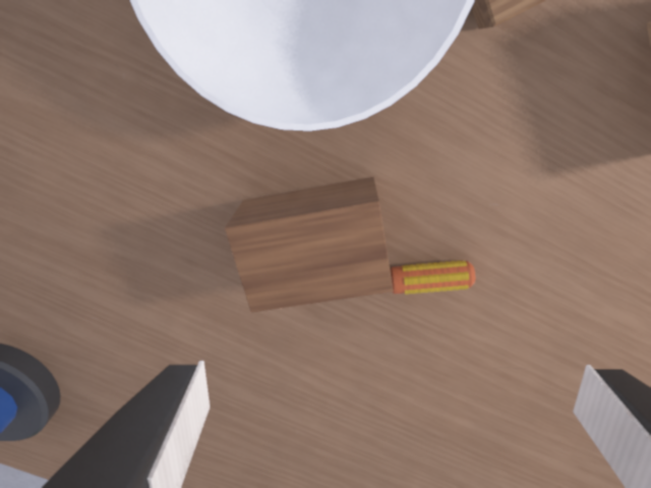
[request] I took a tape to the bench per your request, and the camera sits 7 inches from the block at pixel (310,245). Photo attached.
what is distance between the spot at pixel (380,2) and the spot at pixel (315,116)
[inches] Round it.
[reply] 2
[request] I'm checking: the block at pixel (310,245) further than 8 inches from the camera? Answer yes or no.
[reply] No.
